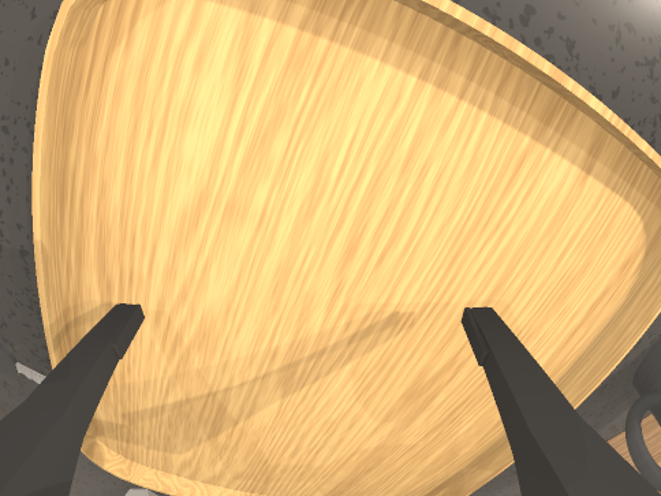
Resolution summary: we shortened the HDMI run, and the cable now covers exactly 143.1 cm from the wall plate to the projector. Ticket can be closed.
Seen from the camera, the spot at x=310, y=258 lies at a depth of 10.8 cm.
